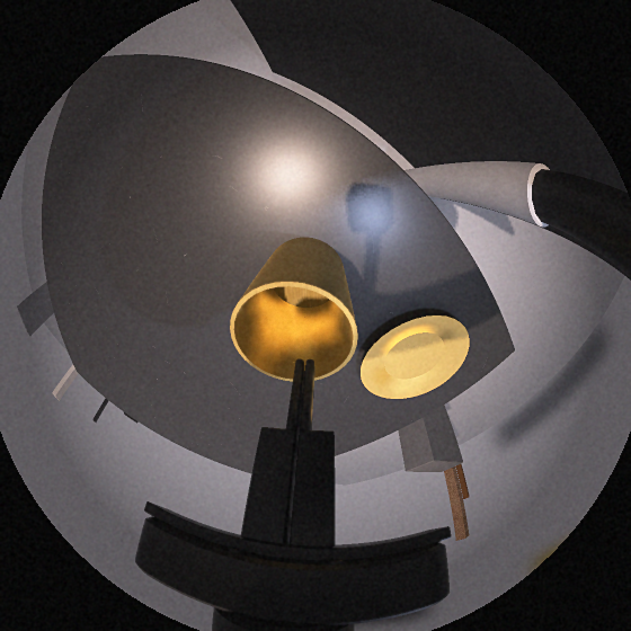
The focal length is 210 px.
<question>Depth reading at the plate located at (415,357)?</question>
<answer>292 mm</answer>
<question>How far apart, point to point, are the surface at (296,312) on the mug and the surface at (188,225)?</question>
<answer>167 mm</answer>
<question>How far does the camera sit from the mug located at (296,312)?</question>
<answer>239 mm</answer>
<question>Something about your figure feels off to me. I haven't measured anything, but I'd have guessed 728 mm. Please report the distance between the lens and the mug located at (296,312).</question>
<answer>239 mm</answer>
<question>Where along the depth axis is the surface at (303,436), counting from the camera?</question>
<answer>84 mm</answer>
